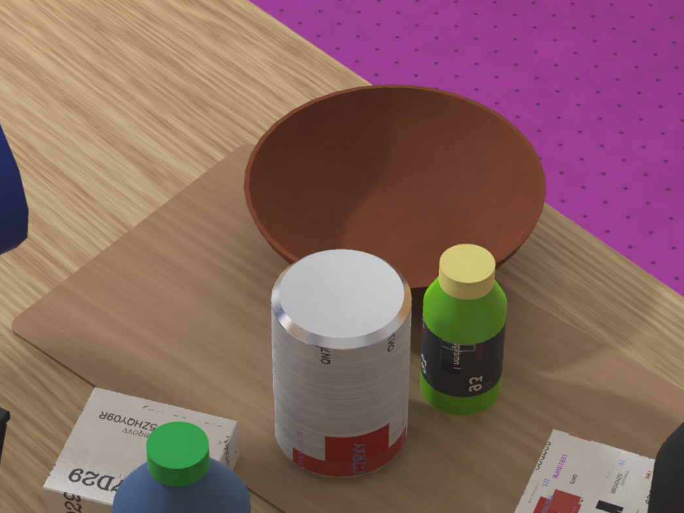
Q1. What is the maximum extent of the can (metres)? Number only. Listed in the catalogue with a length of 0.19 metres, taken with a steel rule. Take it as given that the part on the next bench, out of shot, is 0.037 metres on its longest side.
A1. 0.19

